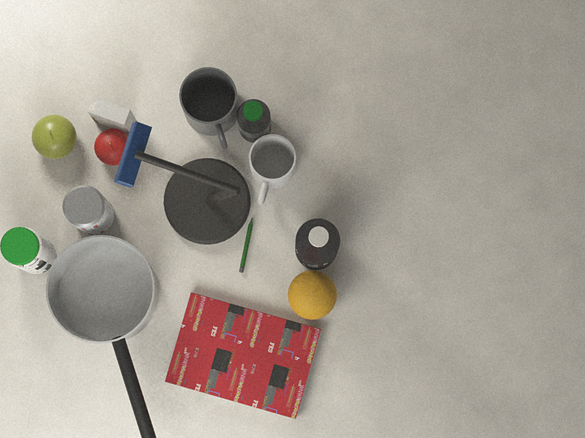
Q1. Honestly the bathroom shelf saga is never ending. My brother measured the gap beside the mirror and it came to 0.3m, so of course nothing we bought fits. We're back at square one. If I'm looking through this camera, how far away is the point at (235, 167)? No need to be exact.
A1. The point at (235, 167) has a depth from the camera of 2.2m.

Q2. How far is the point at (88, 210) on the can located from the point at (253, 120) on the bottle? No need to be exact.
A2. The straight-line distance between the point at (88, 210) on the can and the point at (253, 120) on the bottle is 0.3m.

